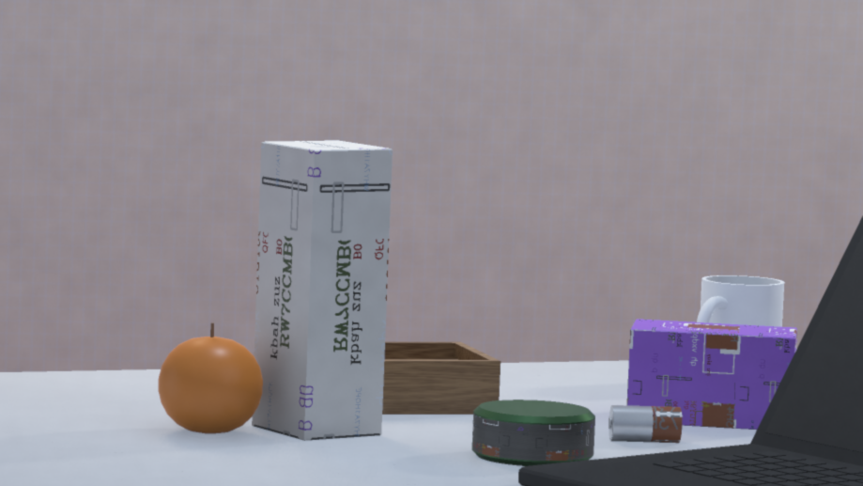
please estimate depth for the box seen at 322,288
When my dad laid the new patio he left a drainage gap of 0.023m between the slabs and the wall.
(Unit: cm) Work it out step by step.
Physical size ≈ 21.2 cm
Edge pixels: (316, 439), (327, 141)
Apparent size = √((327 - 316)² + (439 - 141)²) = 298 px
Focal length ≈ 3680 px
Depth = focal length × physical size / apparent size = 3680 × 21.2 / 298 = 261.8 cm
